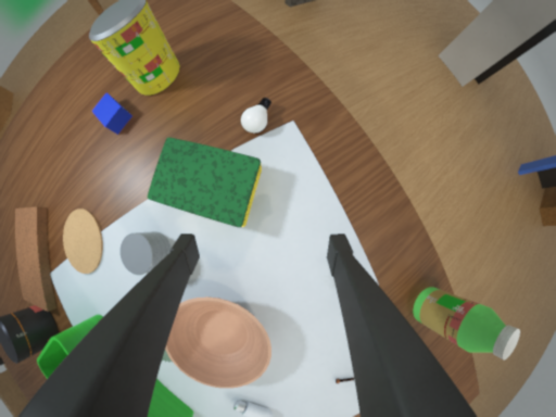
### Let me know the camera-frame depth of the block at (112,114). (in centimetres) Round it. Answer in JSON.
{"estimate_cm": 19}

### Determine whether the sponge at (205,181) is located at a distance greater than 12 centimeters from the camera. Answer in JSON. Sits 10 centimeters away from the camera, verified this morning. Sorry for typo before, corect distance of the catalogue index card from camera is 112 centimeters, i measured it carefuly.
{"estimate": false}

